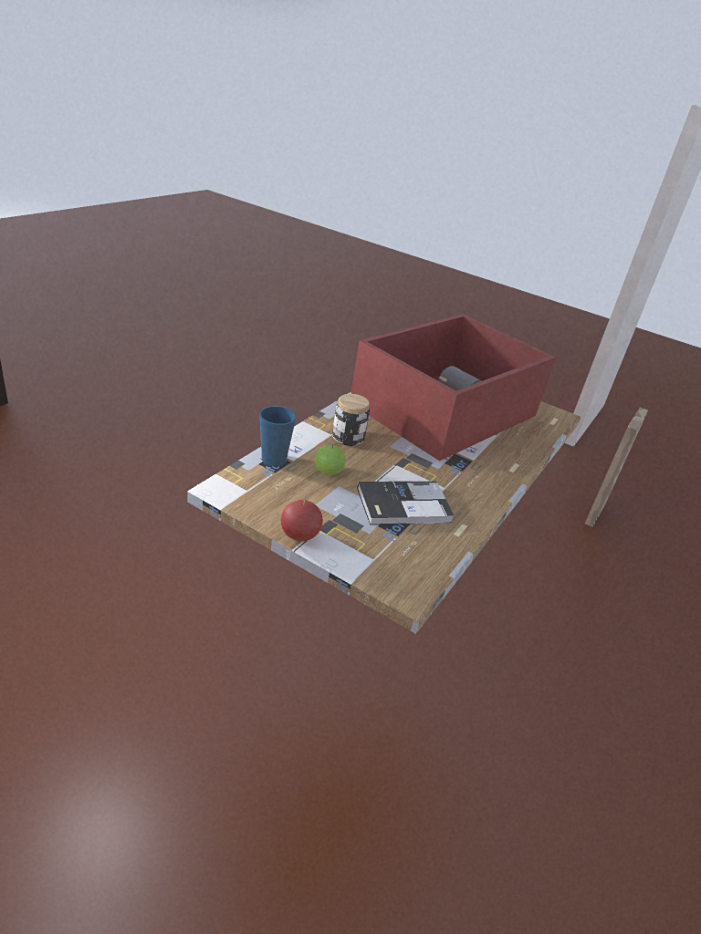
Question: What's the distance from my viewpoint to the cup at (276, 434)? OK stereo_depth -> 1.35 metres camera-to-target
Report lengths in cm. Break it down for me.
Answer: Depth ≈ 135.0 cm (as stated)
Answer: 135.0 cm
